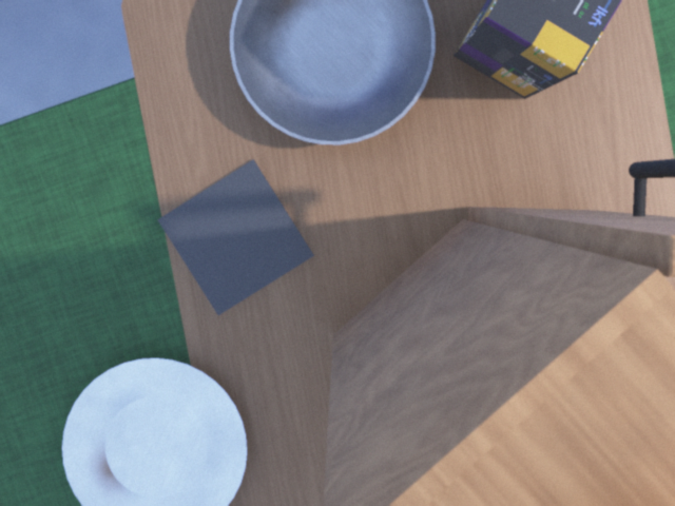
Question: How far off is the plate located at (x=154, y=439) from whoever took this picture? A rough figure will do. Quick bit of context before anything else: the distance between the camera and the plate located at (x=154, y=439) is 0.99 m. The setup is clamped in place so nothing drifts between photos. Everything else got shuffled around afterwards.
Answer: Depth: 0.99 m.

